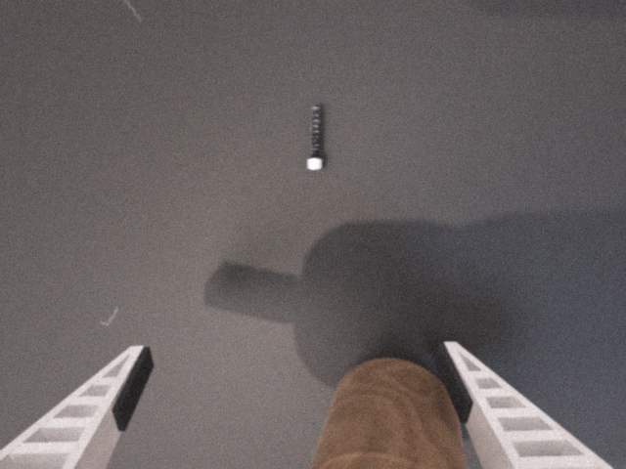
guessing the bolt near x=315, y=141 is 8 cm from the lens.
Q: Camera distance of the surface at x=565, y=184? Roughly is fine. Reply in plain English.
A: Its depth is about 9 cm.
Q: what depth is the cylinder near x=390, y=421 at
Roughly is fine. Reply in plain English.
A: I'd say 9 cm.
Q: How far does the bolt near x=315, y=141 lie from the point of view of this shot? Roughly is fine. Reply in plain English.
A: The camera is 11 cm from the bolt near x=315, y=141.
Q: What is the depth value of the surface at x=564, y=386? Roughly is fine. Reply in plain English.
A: Close to 10 cm.
